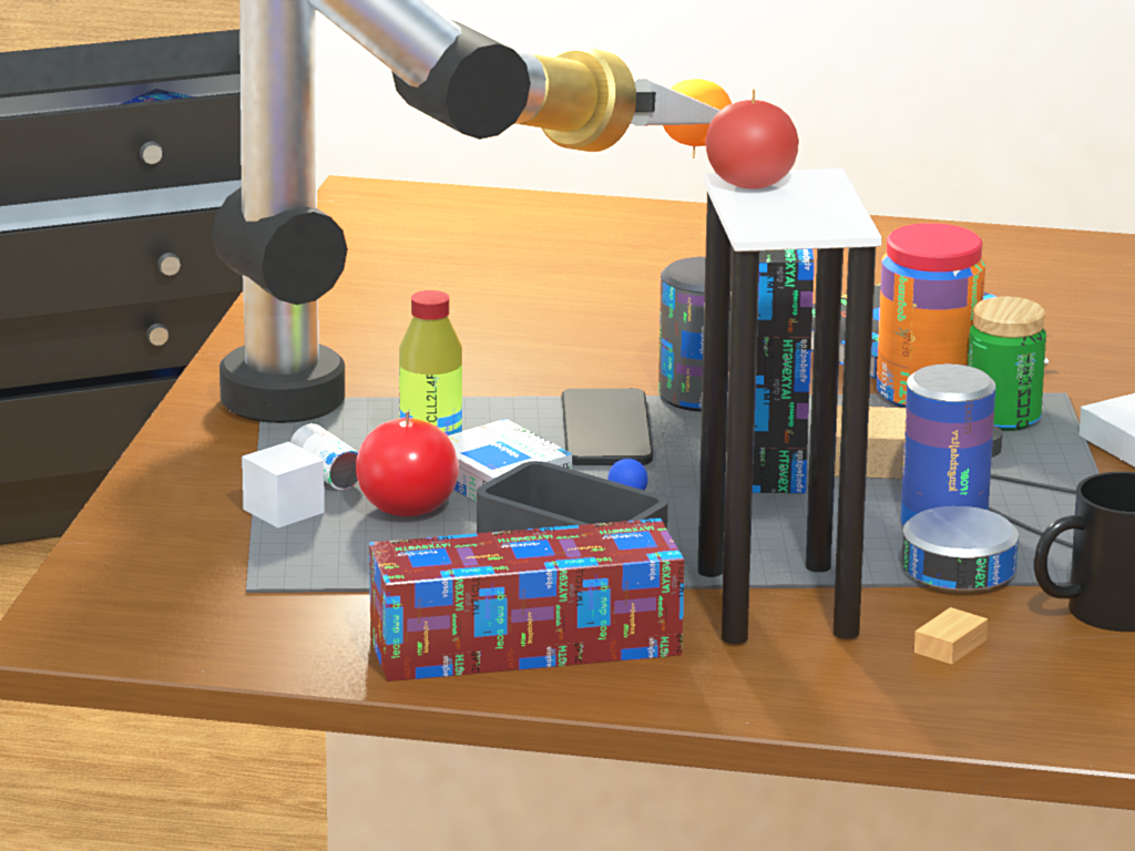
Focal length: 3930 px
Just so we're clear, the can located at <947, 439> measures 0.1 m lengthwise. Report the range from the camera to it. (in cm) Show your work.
True size = 10.0 cm (given)
Edges: (945, 505), (952, 365)
Size in pixels = √((952 − 945)² + (505 − 365)²) = 140 px
Depth = focal length × true size / size in pixels = 3930 × 10.0 / 140 = 280.7 cm
